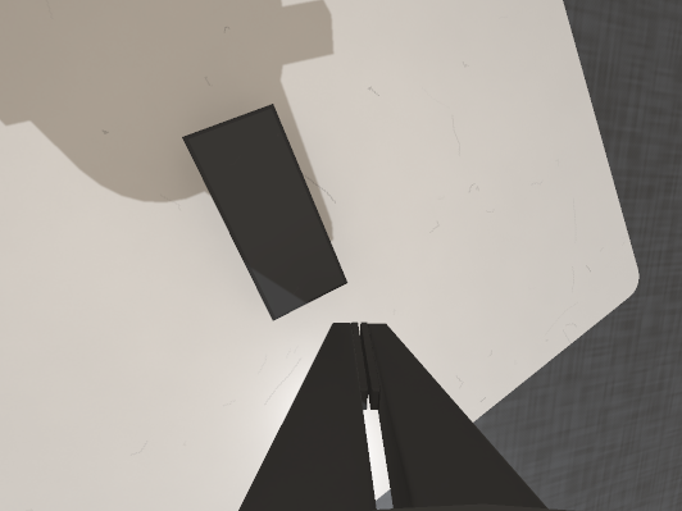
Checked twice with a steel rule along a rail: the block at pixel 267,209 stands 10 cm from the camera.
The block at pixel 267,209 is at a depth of 10 cm.
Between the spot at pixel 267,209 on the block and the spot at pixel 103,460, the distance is 11 cm.
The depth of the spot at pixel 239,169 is 10 cm.
